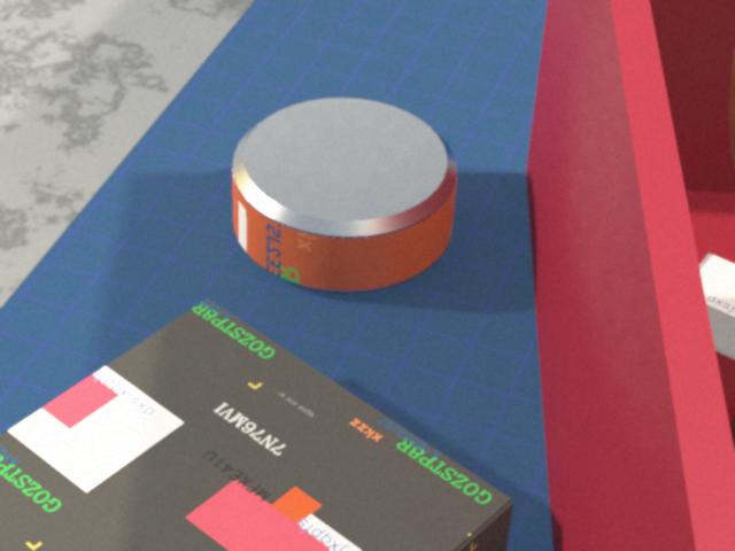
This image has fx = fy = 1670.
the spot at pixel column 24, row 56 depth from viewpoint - 1914 millimeters
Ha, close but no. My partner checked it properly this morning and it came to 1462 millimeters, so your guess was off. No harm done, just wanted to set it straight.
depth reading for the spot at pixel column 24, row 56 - 1462 millimeters
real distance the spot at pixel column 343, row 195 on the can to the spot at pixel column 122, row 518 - 126 millimeters
